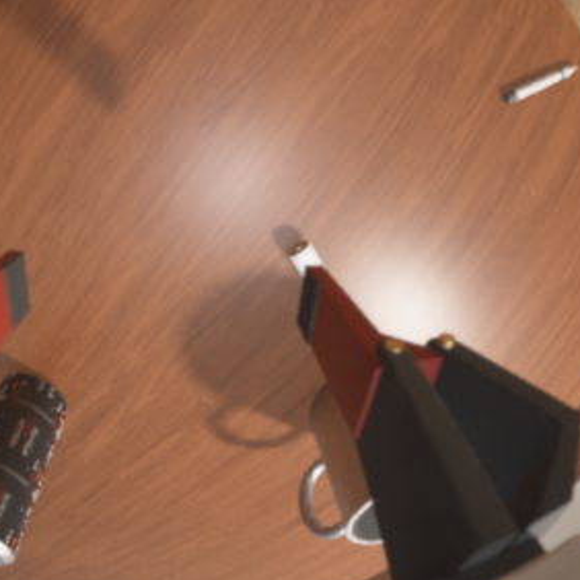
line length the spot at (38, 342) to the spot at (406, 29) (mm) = 303
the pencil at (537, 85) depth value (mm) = 217
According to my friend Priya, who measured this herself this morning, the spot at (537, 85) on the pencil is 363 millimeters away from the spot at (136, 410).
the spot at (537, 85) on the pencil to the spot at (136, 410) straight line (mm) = 363
